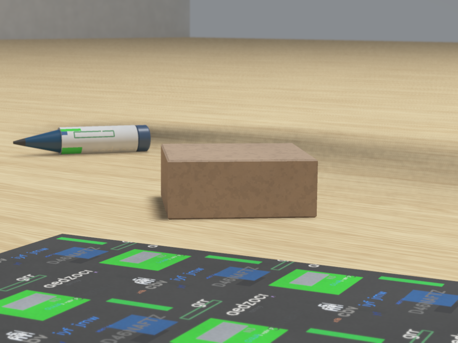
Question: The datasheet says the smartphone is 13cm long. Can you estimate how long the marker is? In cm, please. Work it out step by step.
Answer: Depth: about 65.1 cm
Edges: (13, 142), (150, 137)
Span in pixels = sqrt((150 - 13)^2 + (142 - 137)^2) = 137 px
Focal length: about 1000 px
True span = depth * span in pixels / focal length = 65.1 * 137 / 1000 = 8.9 cm
